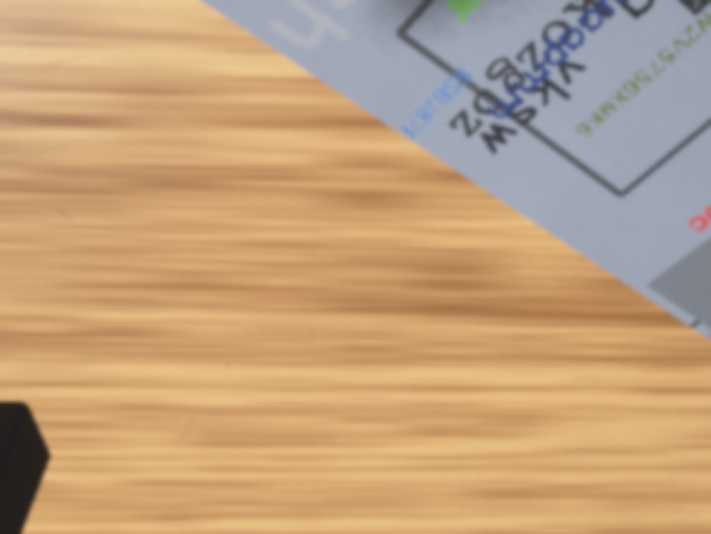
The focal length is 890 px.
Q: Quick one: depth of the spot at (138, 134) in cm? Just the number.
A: 19.9
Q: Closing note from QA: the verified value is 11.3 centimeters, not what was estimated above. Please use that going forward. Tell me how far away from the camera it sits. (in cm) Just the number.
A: 11.3
